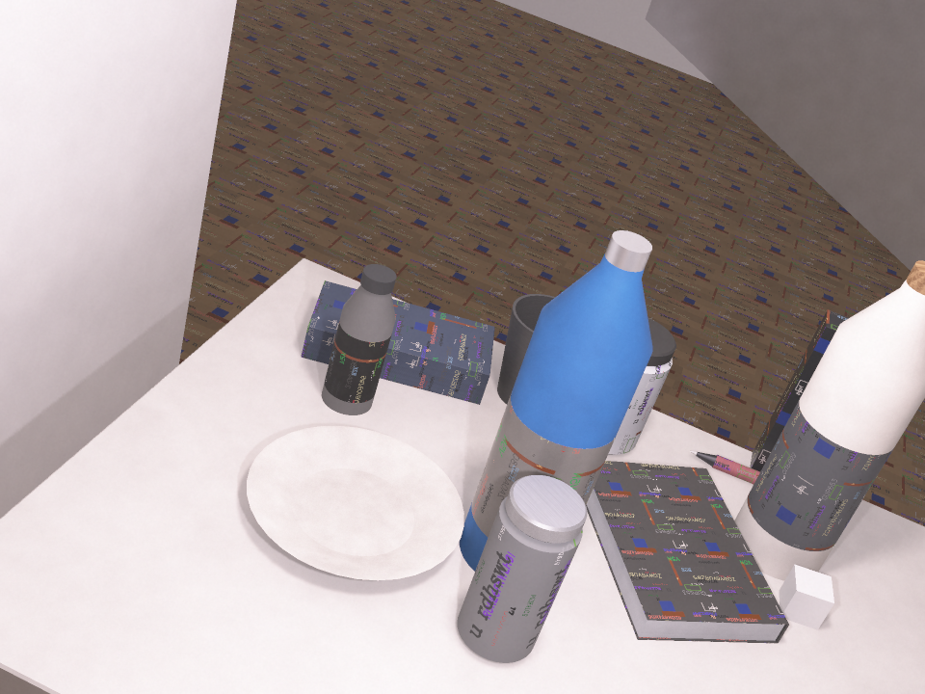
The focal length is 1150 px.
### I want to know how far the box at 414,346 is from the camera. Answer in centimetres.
Close to 112.8 centimetres.

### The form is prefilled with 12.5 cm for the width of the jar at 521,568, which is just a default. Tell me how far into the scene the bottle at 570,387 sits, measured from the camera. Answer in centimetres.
83.2 centimetres or so.

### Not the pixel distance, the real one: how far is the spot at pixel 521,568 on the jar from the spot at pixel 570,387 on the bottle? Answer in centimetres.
Somewhere around 13.4 centimetres.

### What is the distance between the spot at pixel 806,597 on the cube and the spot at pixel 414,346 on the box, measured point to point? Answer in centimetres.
Roughly 42.9 centimetres in a straight line.

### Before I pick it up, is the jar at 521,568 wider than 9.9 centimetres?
No.

